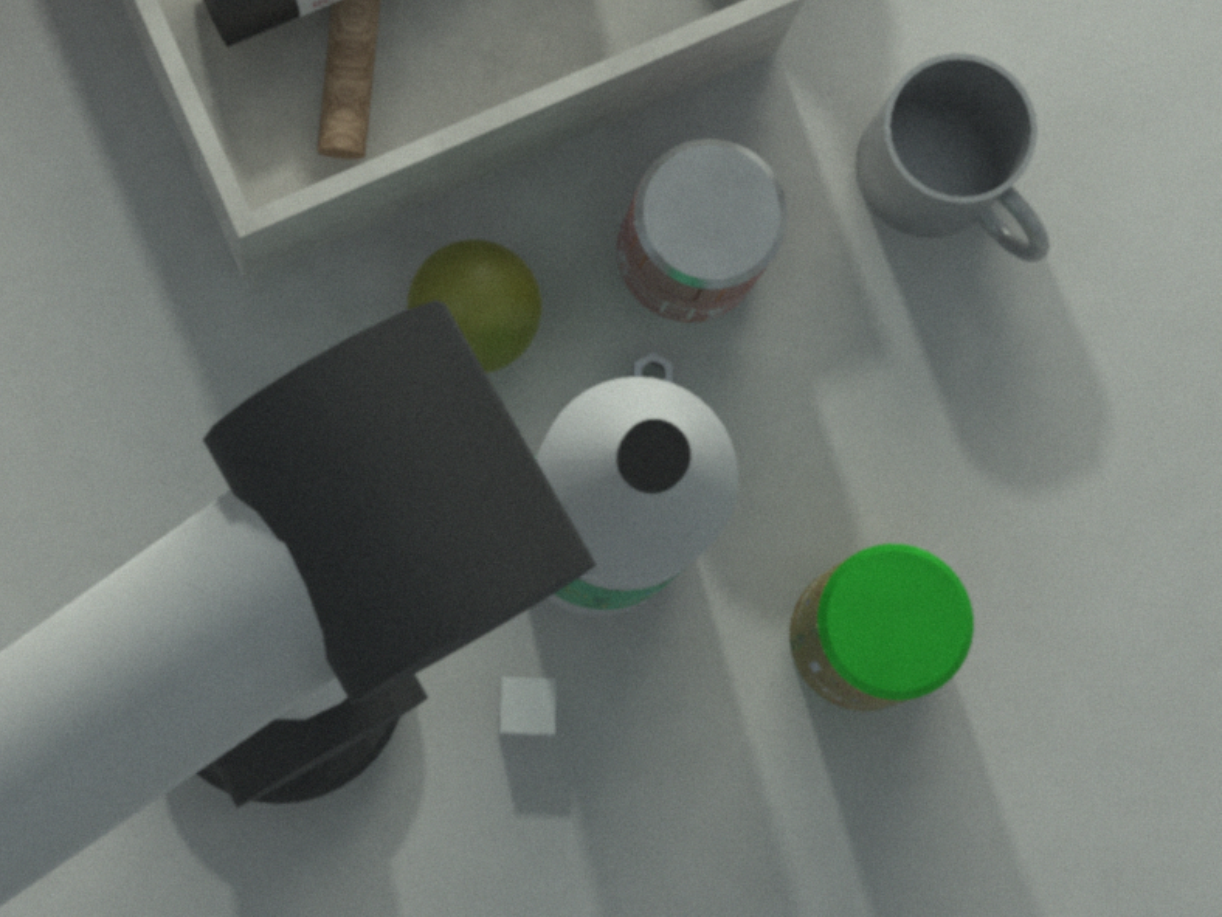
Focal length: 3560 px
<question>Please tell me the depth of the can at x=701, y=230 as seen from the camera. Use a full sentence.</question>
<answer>The can at x=701, y=230 has a depth from the camera of 1.71 metres.</answer>
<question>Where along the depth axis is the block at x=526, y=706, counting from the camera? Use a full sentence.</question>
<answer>The depth of the block at x=526, y=706 is 1.75 metres.</answer>
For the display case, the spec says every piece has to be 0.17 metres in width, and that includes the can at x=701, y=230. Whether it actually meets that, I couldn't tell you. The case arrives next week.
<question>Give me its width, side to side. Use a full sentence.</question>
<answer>The width of the can at x=701, y=230 is 0.07 metres.</answer>
